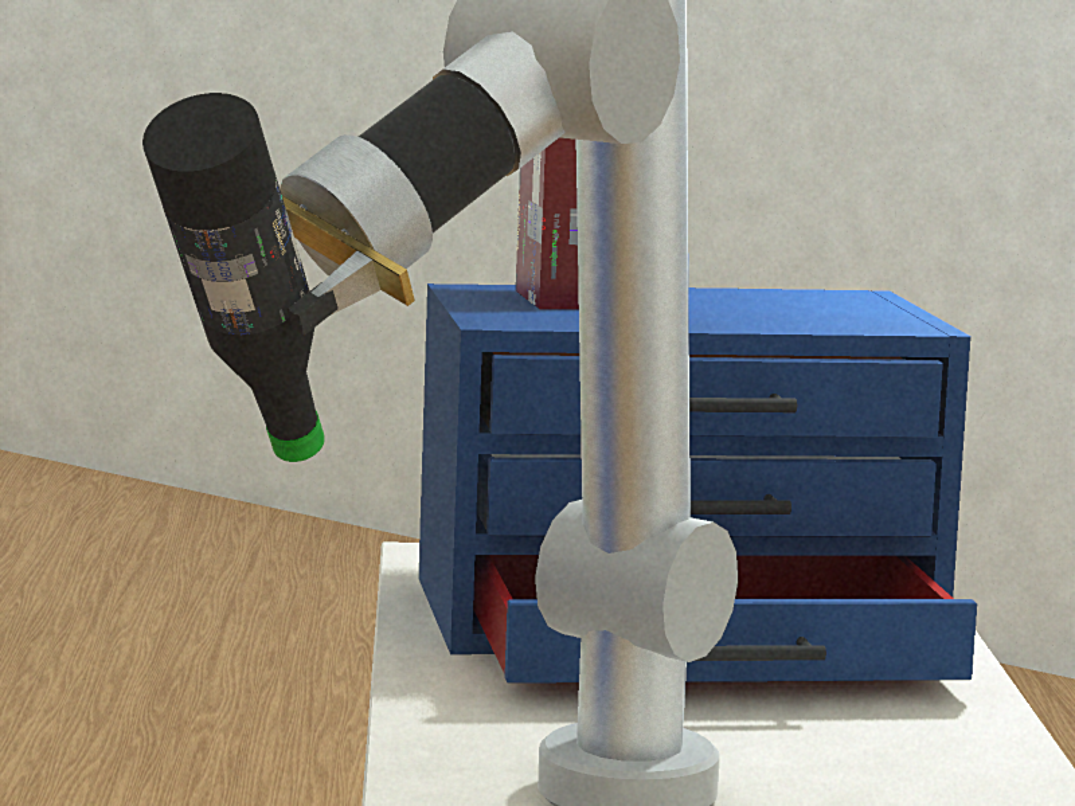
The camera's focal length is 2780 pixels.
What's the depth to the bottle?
1.42 m
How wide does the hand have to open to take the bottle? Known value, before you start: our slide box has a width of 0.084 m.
0.06 m
